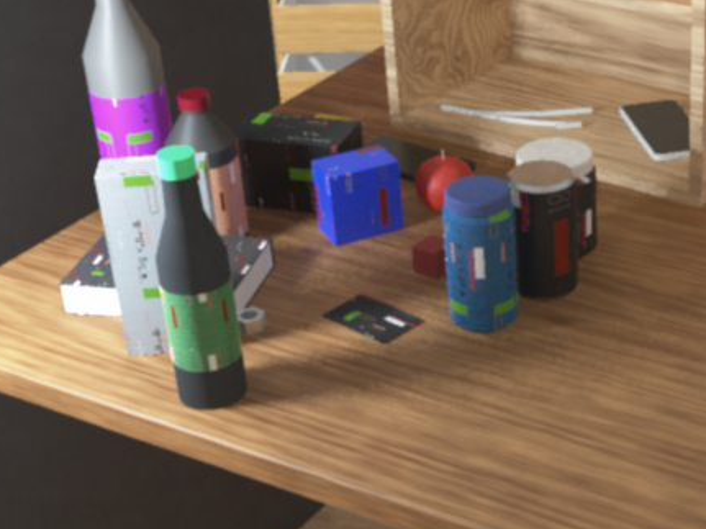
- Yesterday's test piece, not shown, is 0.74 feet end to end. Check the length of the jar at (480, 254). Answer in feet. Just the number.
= 0.5
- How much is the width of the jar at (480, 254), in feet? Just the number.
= 0.2
